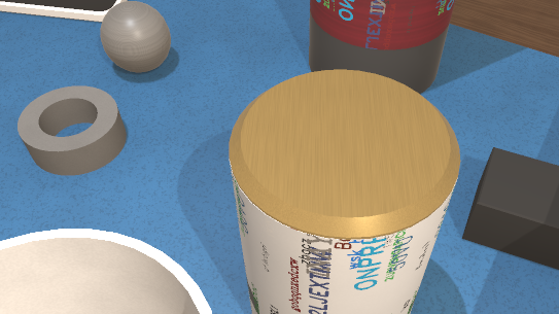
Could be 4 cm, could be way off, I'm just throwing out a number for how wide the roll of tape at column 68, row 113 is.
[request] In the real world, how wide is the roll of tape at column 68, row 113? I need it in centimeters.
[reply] About 5.2 centimetres.
